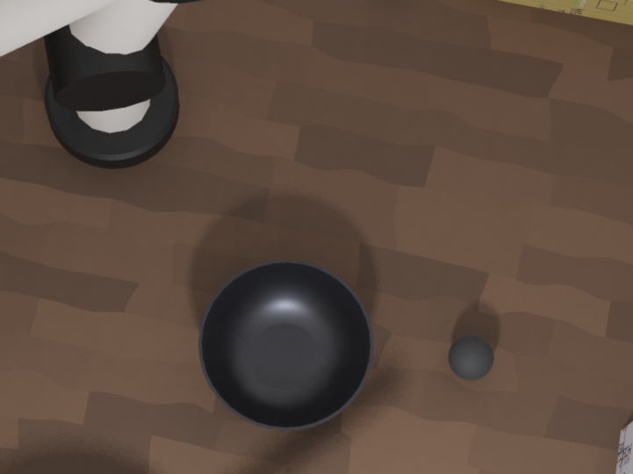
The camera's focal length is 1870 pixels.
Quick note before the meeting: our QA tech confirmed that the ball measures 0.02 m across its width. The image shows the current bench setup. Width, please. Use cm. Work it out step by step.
Physical size ≈ 2.0 cm (as stated)
There's nothing to calculate: the width is 2.0 cm.
